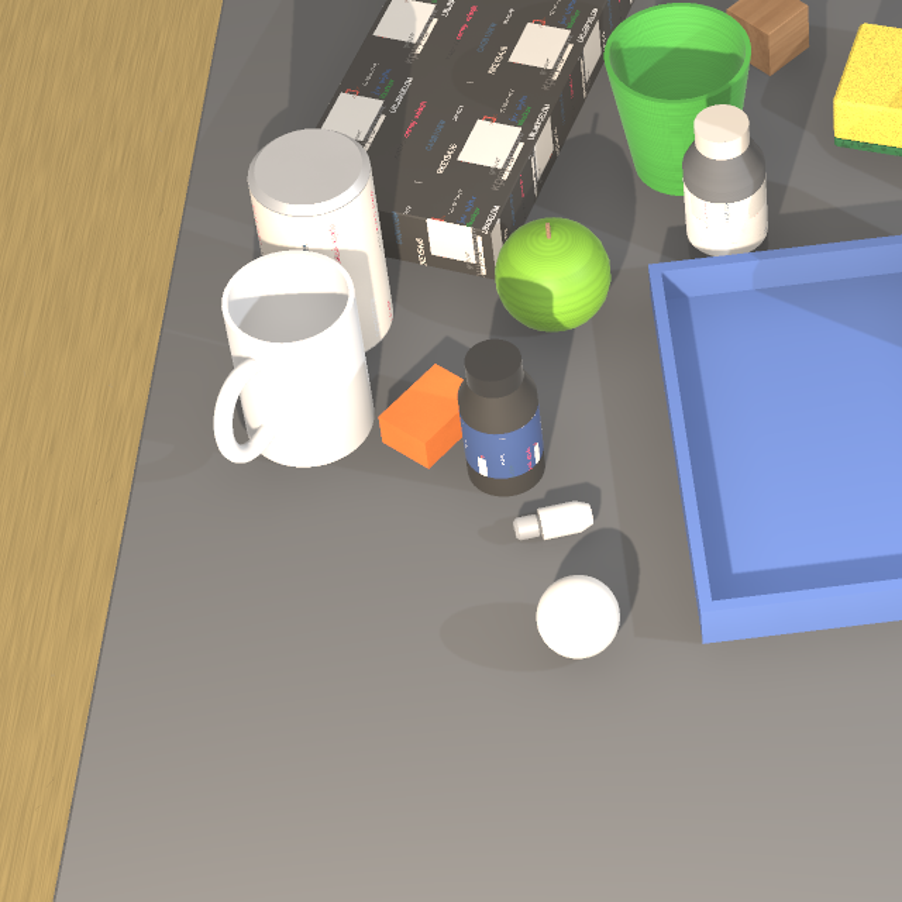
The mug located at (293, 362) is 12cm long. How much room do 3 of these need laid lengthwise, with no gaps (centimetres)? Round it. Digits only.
36
